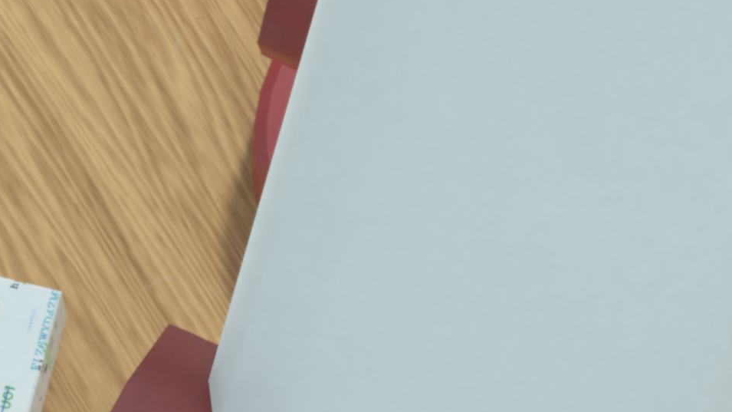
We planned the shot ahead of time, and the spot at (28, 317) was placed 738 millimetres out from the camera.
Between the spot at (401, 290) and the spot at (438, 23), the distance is 35 millimetres.
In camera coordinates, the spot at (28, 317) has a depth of 738 millimetres.
